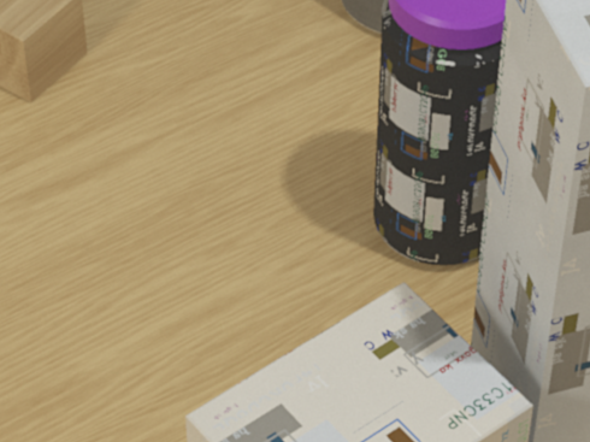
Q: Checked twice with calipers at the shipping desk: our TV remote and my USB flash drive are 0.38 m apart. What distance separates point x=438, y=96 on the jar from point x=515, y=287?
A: 0.176 m
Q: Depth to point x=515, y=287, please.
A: 0.705 m
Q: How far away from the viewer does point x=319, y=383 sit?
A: 0.689 m
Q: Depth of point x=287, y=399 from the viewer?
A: 0.685 m
